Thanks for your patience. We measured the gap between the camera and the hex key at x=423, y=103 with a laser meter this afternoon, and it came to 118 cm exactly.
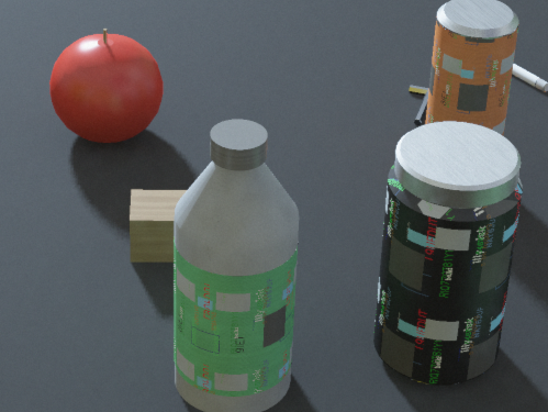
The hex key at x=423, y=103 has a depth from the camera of 118 cm.
